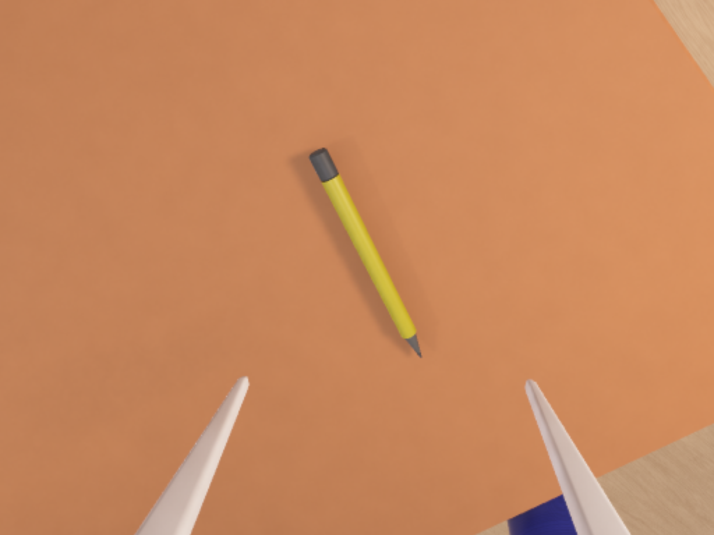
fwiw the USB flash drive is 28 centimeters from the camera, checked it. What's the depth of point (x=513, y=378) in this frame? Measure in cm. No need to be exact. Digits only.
29

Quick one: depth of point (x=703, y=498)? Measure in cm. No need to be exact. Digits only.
175

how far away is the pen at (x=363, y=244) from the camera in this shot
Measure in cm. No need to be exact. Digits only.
24

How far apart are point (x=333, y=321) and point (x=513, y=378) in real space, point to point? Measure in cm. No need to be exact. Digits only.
13

